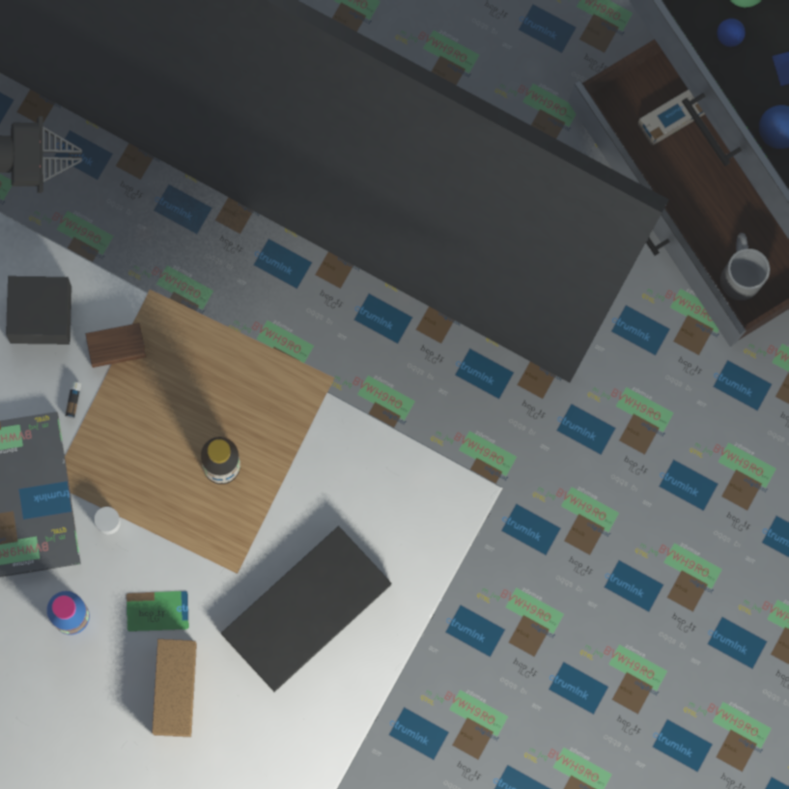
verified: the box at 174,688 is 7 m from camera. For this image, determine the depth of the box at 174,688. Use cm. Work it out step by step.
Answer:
Depth = 700.0 cm (as stated)
No estimate is needed, so the answer is 700.0 cm.
